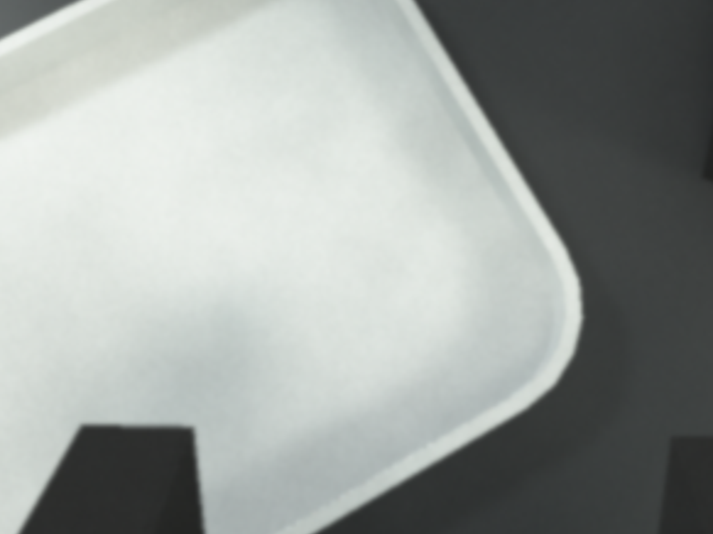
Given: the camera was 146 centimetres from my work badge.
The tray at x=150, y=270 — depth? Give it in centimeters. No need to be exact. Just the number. 16
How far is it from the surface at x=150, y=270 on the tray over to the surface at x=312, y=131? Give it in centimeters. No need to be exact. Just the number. 4
